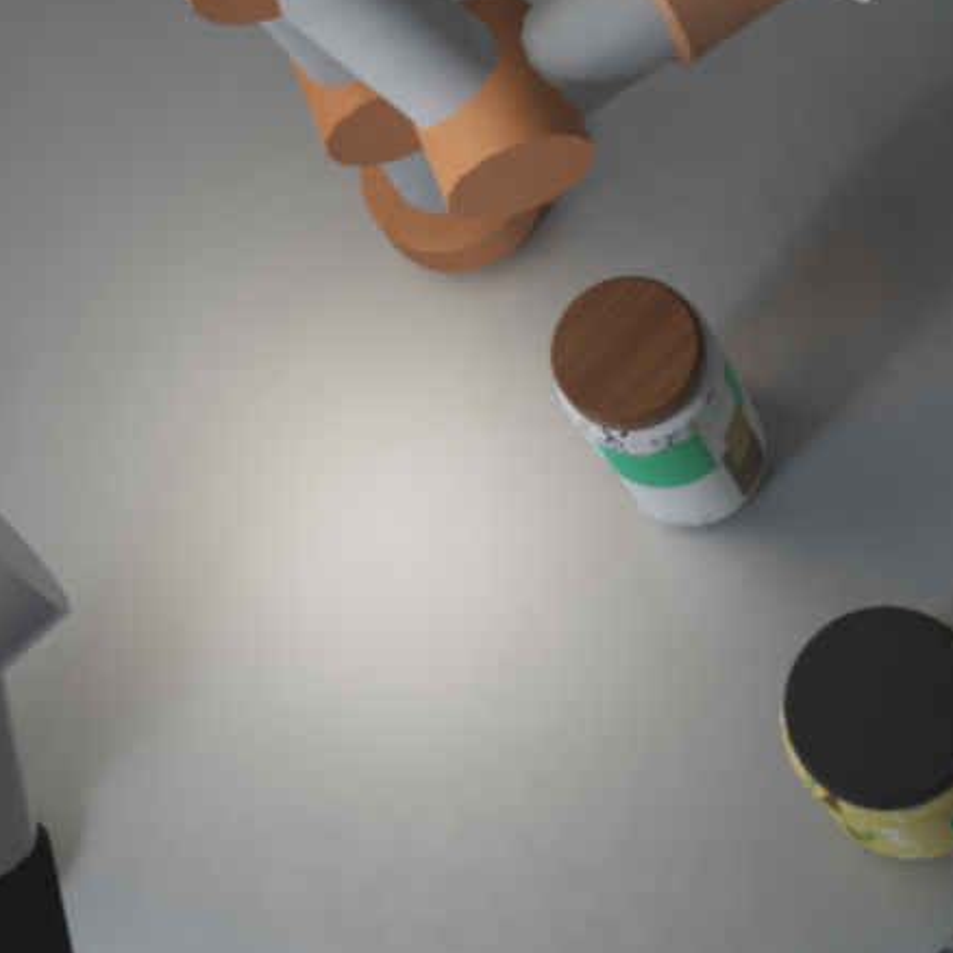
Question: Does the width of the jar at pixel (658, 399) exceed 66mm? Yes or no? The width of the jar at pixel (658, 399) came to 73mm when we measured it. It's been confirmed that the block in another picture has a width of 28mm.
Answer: yes

